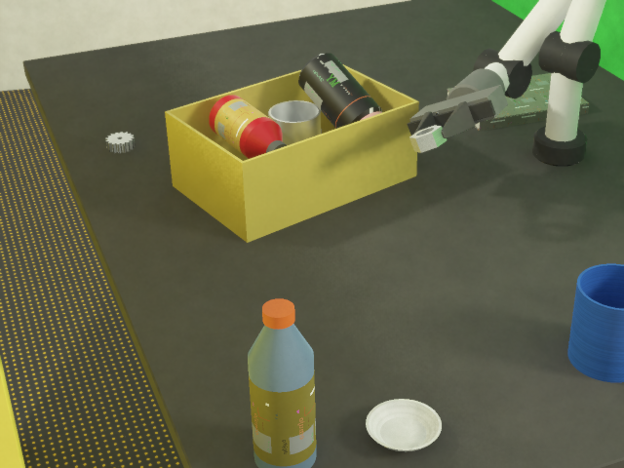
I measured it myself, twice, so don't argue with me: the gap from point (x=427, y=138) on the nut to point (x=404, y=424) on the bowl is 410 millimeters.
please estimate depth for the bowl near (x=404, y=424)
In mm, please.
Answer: about 1098 millimeters
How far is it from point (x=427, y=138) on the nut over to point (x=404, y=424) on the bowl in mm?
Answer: 410 millimeters
